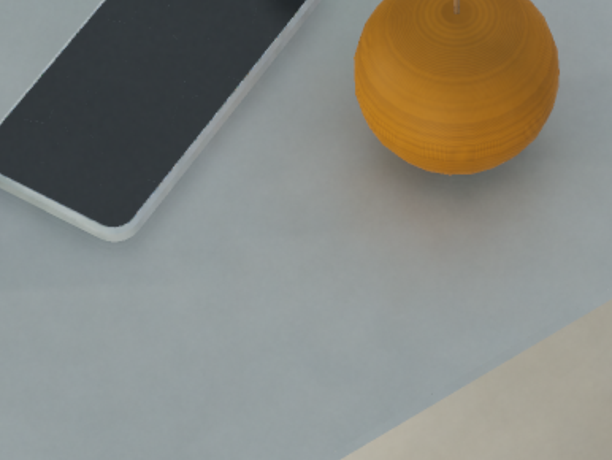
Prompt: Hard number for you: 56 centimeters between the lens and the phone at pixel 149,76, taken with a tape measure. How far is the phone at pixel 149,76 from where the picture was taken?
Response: 56 centimeters

